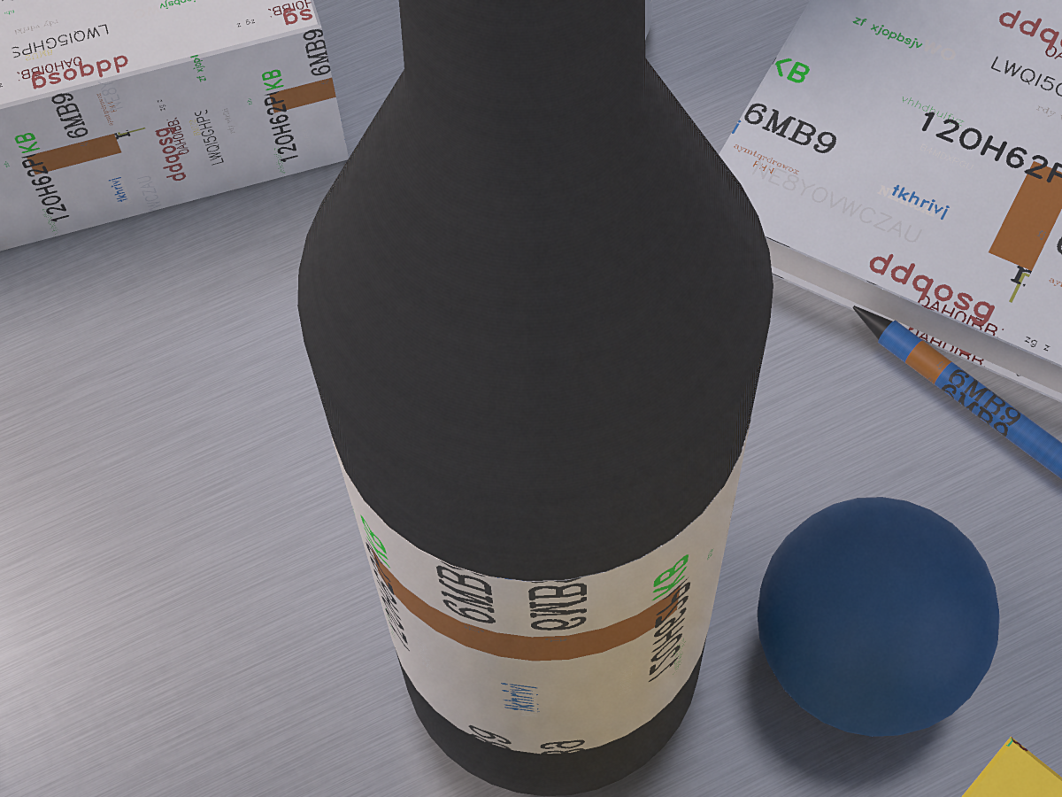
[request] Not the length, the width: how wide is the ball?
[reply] 55mm
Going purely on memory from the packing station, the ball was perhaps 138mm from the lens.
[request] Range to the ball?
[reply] 389mm
